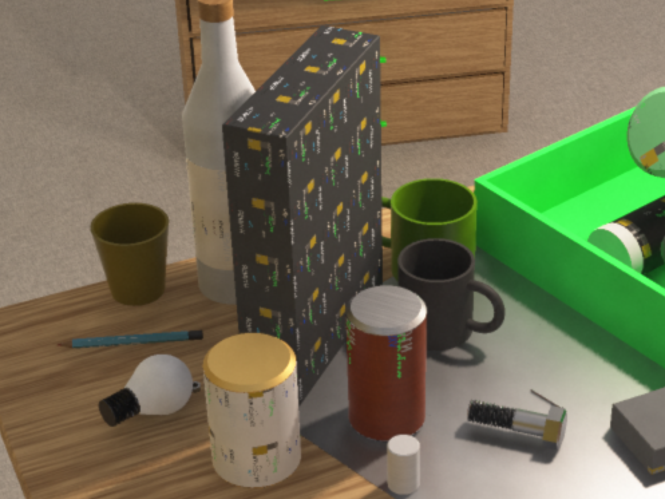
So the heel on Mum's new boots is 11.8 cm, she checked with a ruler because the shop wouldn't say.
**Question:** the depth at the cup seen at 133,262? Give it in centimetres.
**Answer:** 141.7

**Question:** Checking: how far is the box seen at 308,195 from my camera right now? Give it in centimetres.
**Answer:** 123.9

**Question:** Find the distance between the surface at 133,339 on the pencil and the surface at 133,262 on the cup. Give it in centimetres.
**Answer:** 7.2

